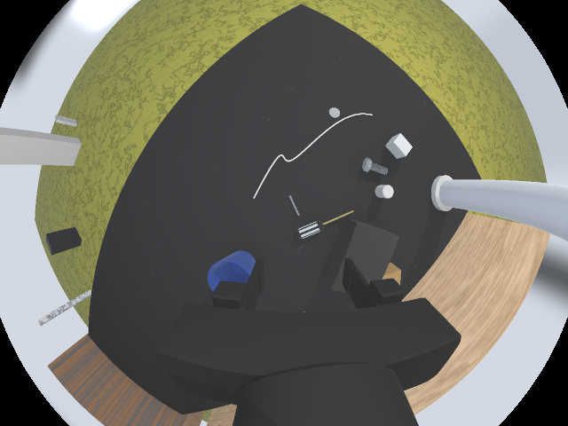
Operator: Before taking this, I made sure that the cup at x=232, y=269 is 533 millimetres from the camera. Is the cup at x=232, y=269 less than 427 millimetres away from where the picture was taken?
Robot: No
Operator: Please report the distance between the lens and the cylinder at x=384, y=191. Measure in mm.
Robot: ~447 millimetres
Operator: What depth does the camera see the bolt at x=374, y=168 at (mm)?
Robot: ~467 millimetres
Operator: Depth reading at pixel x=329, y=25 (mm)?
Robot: ~427 millimetres
